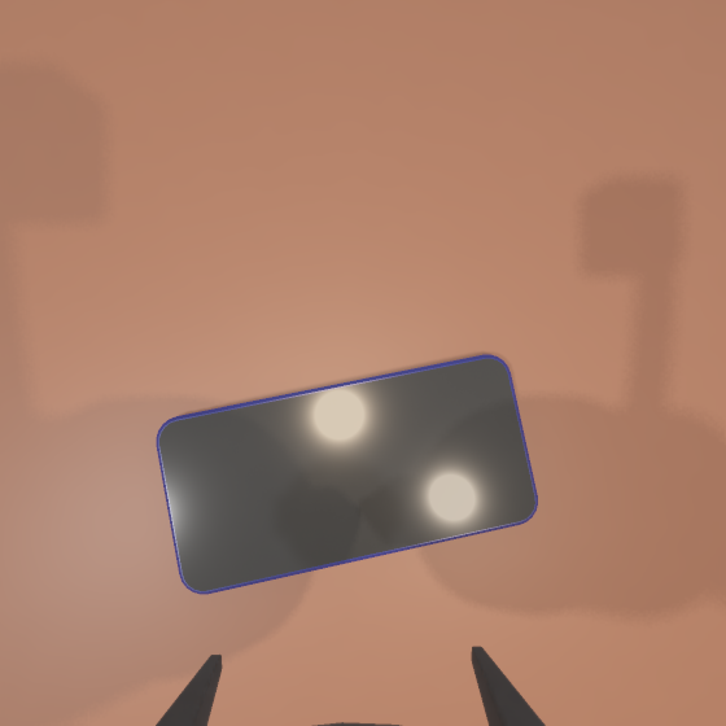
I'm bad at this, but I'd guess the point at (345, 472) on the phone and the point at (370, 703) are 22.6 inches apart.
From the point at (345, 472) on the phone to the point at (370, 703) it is 4 inches.
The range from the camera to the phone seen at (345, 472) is 9.2 inches.
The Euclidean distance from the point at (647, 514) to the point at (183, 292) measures 9.3 inches.
